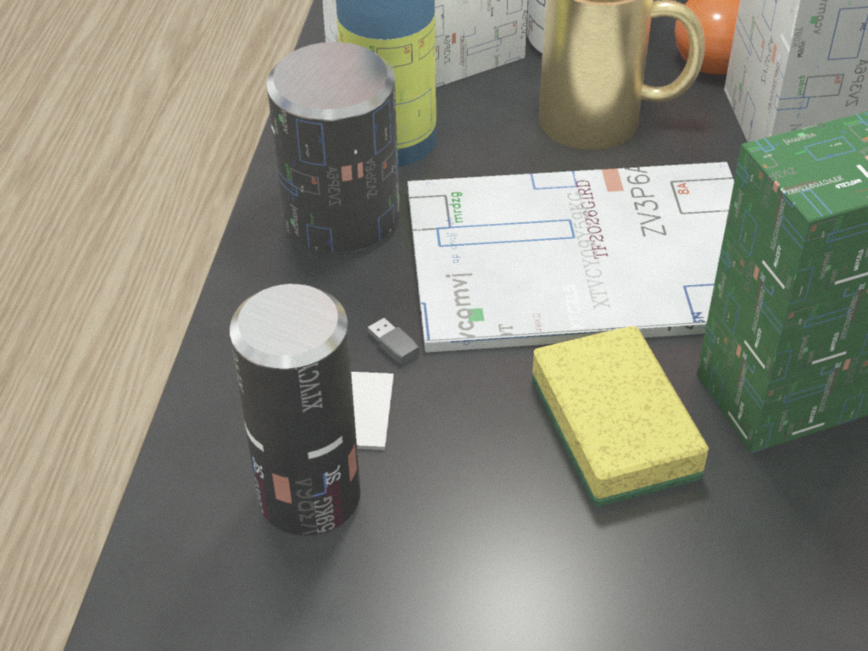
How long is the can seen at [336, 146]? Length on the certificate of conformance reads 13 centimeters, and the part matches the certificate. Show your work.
Actual size = 13.0 cm (your figure)
Answer: 13.0 cm
